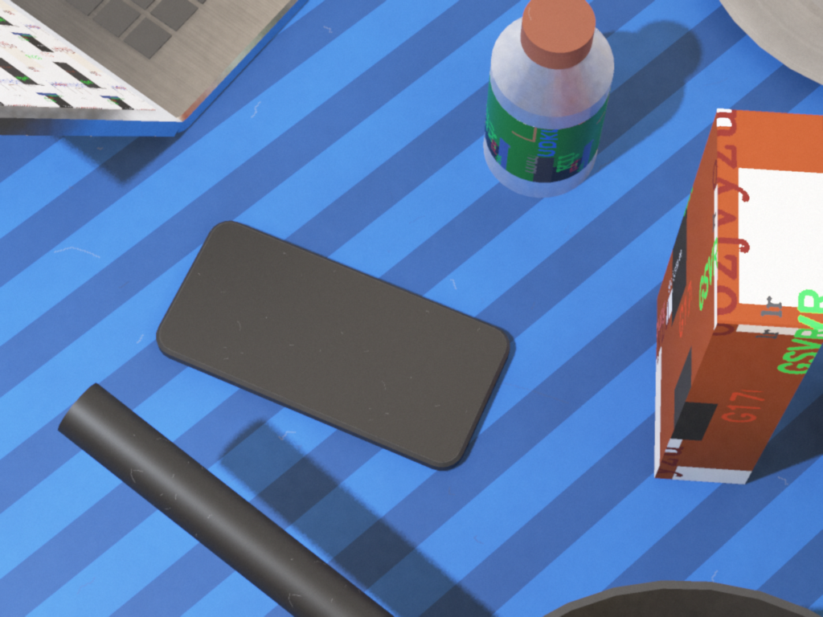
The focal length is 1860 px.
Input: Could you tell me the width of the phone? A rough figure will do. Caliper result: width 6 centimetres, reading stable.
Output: 6 centimetres.
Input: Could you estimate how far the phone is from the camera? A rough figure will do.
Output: 69 centimetres.
